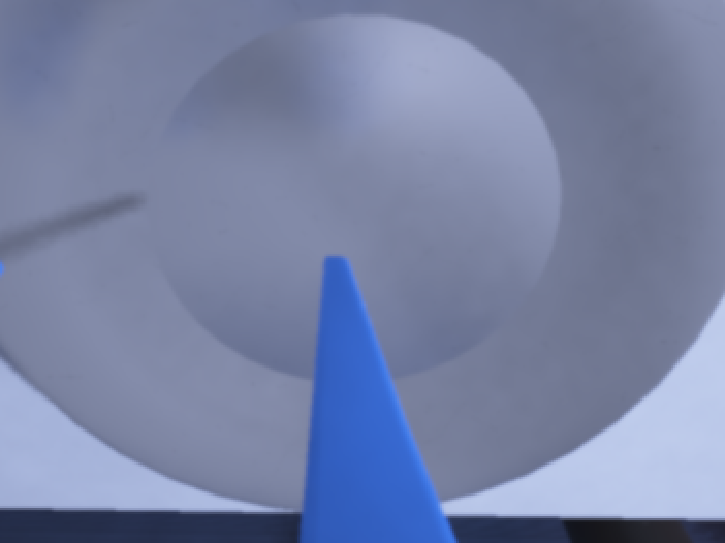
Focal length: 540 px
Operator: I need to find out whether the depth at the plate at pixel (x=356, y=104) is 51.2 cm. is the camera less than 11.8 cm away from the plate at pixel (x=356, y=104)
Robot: Nope
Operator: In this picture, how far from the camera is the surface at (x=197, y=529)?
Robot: 63.5 cm
